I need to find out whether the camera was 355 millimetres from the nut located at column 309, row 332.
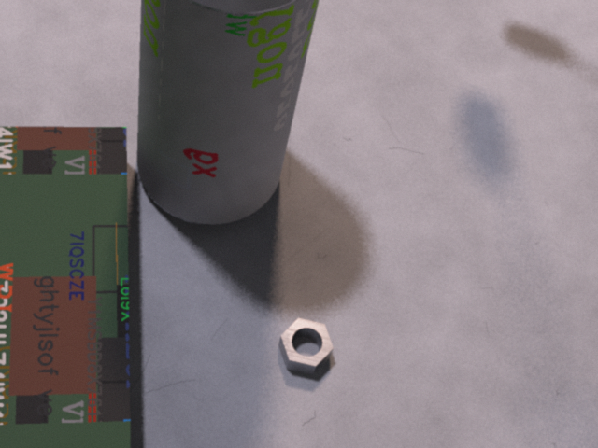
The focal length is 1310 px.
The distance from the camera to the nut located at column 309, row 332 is 453 millimetres.
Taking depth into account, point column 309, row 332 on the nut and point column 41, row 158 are 110 millimetres apart.
